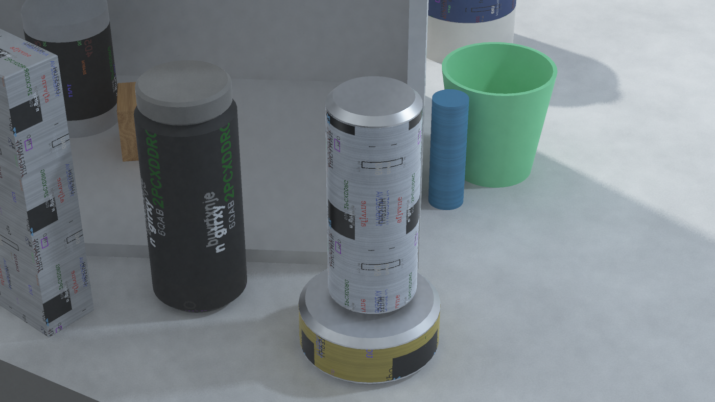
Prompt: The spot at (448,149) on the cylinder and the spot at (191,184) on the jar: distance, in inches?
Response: 8.1 in

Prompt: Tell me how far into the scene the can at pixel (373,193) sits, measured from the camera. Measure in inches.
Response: 27.6 in

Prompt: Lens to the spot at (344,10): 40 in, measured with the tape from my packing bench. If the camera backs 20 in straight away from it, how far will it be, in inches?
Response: 60 in

